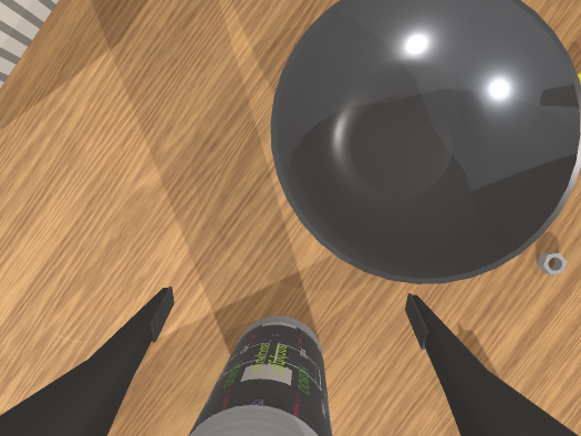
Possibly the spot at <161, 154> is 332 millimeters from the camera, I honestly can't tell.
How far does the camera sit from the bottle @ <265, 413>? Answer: 124 millimeters
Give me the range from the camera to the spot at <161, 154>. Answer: 242 millimeters
